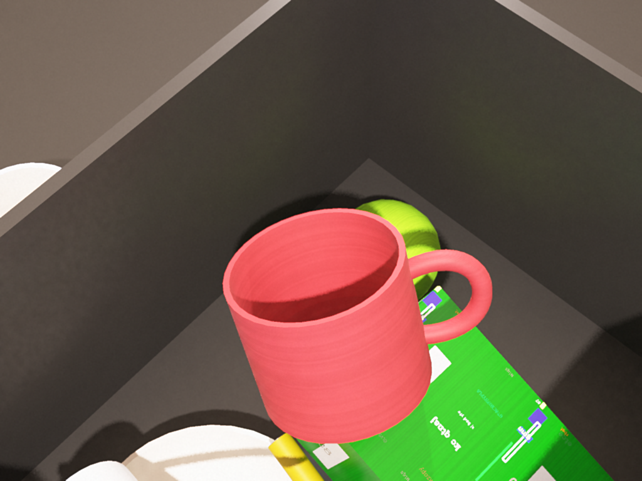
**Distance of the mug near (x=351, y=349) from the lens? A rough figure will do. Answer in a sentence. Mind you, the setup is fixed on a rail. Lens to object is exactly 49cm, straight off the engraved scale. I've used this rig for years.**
The depth is 49cm.

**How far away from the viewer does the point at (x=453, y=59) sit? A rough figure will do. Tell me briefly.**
Depth: 62cm.

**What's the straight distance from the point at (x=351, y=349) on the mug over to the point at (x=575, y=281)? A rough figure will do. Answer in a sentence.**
I get 24cm.

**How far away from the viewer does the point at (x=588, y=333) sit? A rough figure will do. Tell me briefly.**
70cm.

